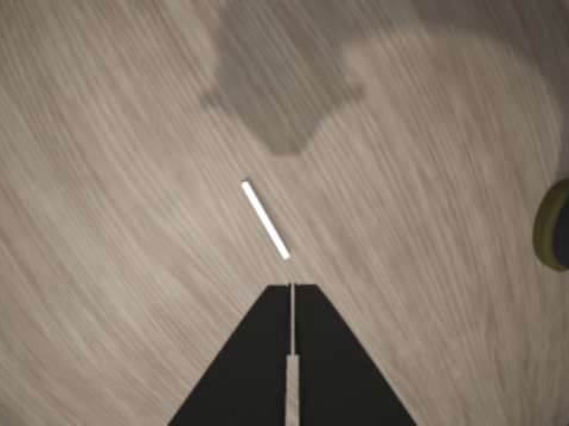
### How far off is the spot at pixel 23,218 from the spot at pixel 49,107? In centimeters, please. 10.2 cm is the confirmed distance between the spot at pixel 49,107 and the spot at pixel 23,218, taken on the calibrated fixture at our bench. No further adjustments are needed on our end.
10.2 cm

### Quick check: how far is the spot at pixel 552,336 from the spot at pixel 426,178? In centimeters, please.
approx. 28.2 cm

